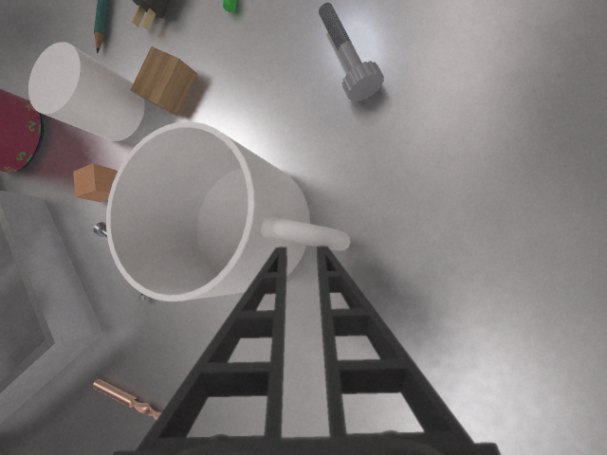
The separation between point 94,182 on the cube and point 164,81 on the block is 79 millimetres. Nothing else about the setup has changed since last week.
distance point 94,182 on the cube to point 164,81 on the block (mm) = 79
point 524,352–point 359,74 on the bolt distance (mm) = 144
